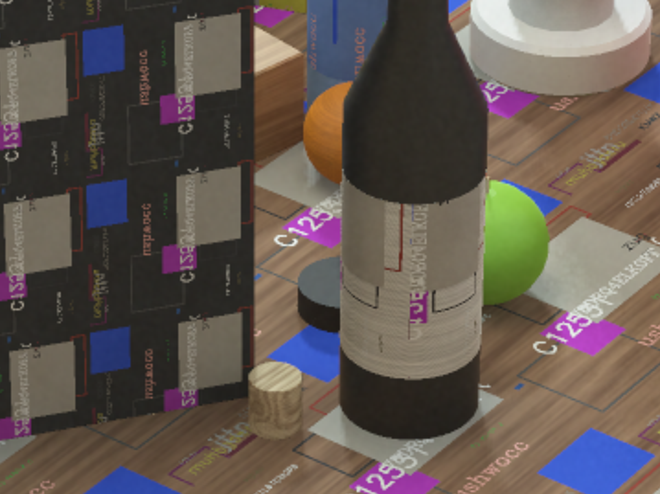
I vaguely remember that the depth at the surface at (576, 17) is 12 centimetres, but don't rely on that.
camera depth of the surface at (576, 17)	255 centimetres
